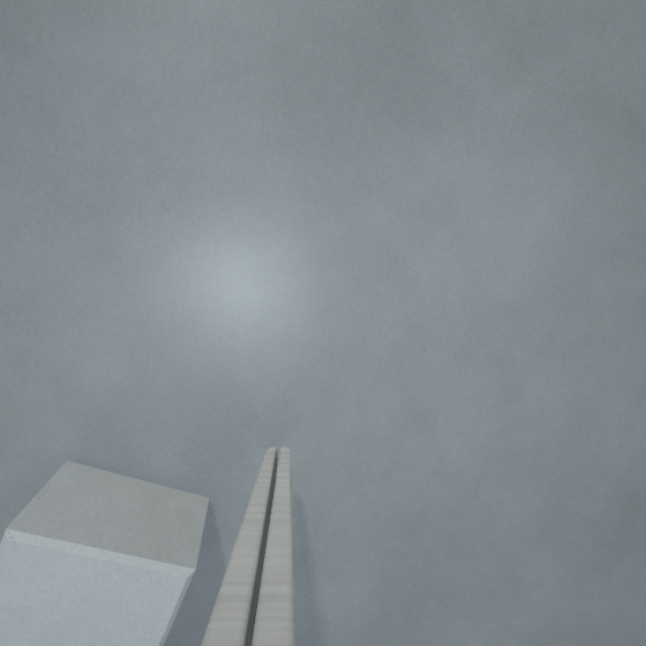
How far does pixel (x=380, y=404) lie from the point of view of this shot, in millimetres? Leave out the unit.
113
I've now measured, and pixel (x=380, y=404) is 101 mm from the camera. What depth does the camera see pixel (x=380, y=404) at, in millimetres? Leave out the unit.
101
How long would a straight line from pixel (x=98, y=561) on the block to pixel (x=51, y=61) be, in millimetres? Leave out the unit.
97
